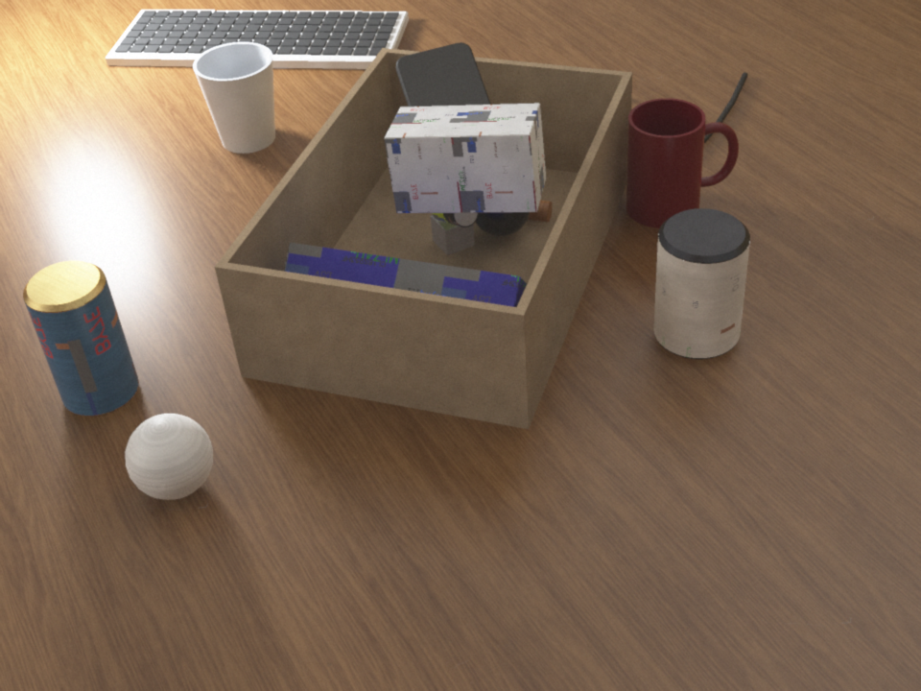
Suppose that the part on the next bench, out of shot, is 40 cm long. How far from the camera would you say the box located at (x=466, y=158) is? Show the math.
Real size ≈ 13.6 cm
Endpoints: (388, 160), (544, 157)
Apparent size = sqrt((544 - 388)^2 + (160 - 157)^2) = 156 px
Focal length ≈ 1240 px
Distance from the camera = focal length * real size / apparent size = 1240 * 13.6 / 156 = 108.1 cm
